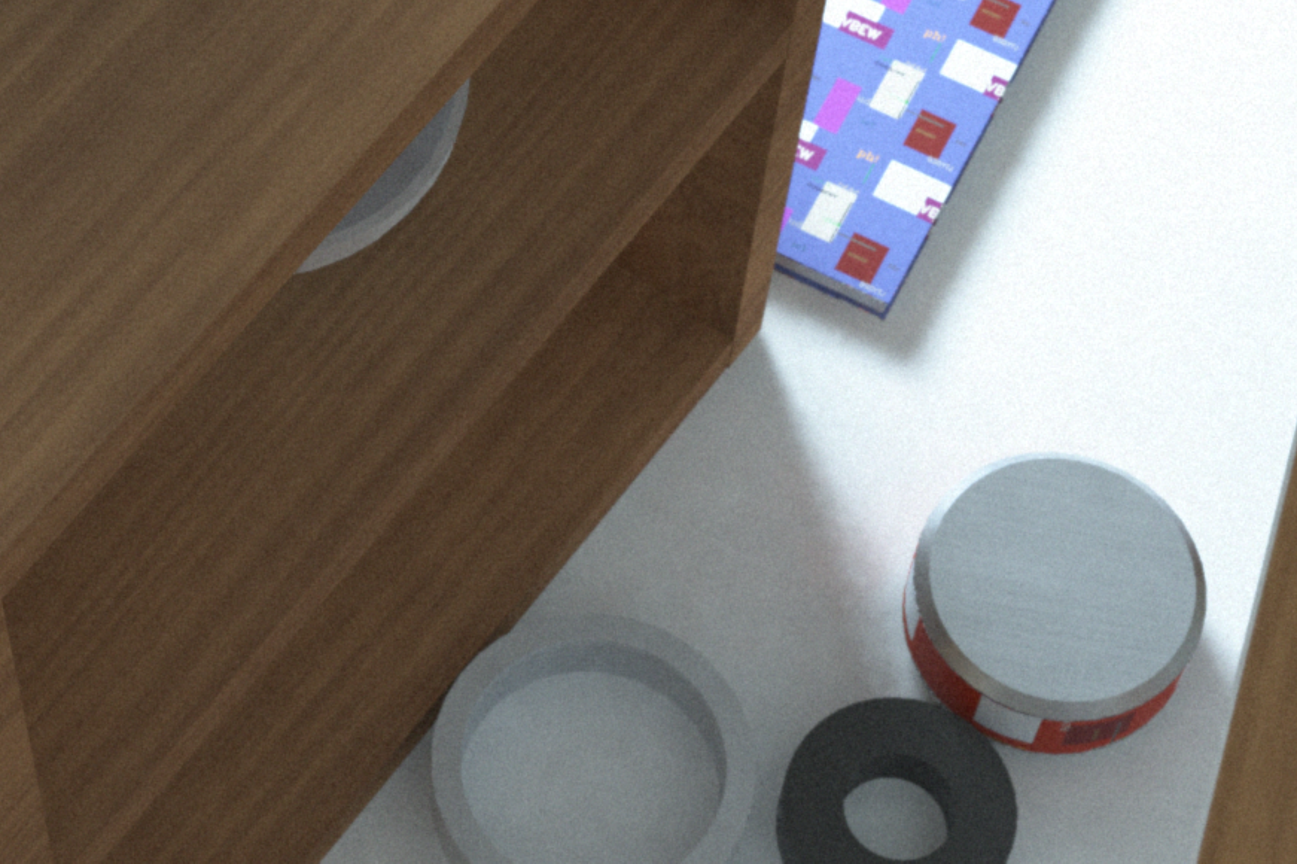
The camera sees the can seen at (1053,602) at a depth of 1.11 metres.
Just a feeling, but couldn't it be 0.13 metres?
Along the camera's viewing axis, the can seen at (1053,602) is 1.11 metres out.
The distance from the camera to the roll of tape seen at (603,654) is 1.12 metres.
